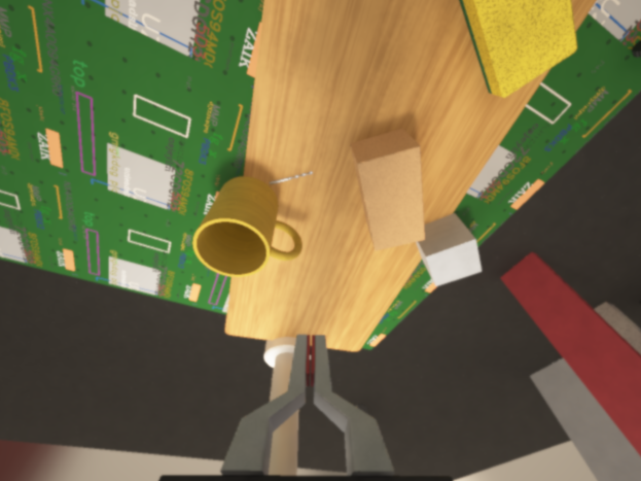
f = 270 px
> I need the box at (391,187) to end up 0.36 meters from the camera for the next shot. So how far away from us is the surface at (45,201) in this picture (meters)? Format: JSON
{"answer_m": 0.326}
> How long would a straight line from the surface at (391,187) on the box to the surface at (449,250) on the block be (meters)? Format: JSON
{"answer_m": 0.116}
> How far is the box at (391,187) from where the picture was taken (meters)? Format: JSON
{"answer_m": 0.262}
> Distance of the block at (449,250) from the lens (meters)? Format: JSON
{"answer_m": 0.314}
